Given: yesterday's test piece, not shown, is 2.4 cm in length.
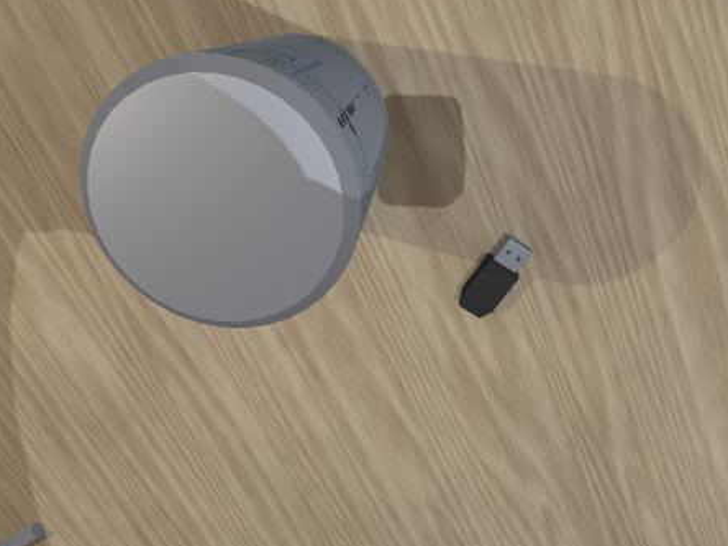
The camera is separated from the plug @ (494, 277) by 27.4 cm.
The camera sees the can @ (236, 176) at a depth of 16.2 cm.
